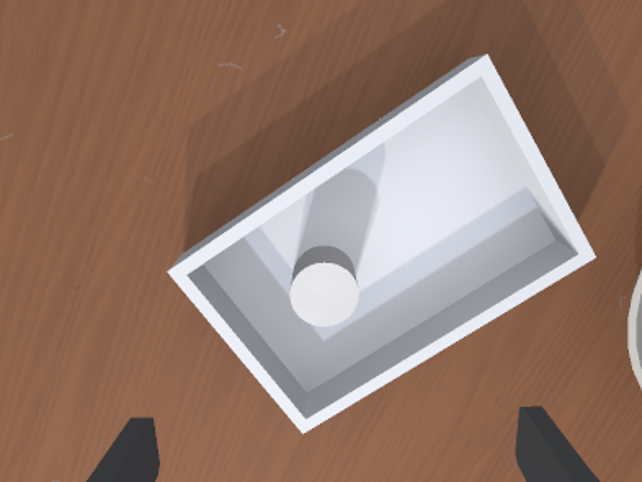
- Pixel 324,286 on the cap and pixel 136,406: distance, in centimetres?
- 10.1 cm
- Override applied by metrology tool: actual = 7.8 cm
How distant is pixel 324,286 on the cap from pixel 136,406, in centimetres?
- 7.8 cm
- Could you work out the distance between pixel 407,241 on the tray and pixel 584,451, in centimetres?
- 10.1 cm
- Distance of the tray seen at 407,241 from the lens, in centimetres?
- 13.8 cm
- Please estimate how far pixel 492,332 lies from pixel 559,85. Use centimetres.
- 7.5 cm
